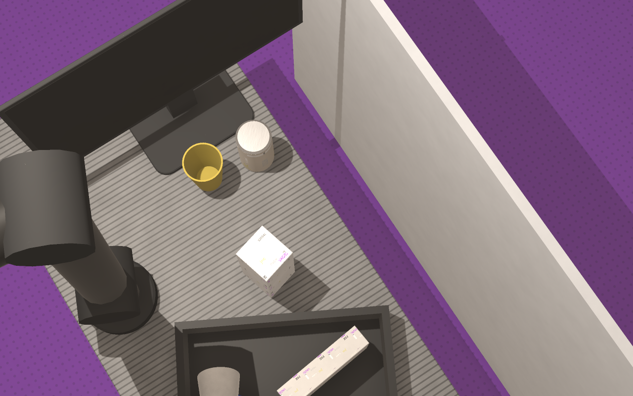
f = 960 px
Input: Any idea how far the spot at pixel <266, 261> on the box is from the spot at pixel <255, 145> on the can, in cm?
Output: 23.4 centimeters
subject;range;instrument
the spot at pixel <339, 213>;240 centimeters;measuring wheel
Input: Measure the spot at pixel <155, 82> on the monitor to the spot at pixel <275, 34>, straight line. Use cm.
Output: 24.3 centimeters
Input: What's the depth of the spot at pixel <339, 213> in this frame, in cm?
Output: 240 centimeters
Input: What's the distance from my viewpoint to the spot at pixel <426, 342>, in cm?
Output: 232.1 centimeters
